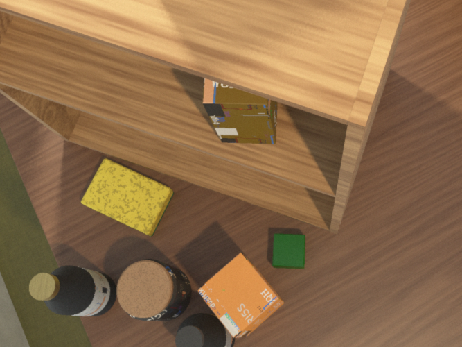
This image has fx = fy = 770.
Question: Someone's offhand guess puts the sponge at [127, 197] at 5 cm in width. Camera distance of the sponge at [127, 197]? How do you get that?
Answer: Physical size: about 7.2 cm
Opposite edges: (116, 220), (138, 174)
Size in pixels = sqrt((138 - 116)^2 + (220 - 174)^2) = 51 px
Depth = focal length * physical size / size in pixels = 770 * 7.2 / 51 = 108.7 cm
